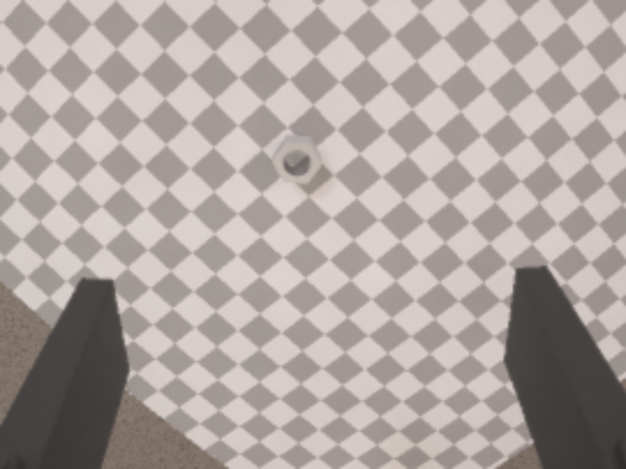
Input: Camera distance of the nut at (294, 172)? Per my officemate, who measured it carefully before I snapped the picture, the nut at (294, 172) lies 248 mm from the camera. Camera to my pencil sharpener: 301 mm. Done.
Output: 248 mm
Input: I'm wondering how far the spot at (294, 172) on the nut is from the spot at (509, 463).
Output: 1441 mm
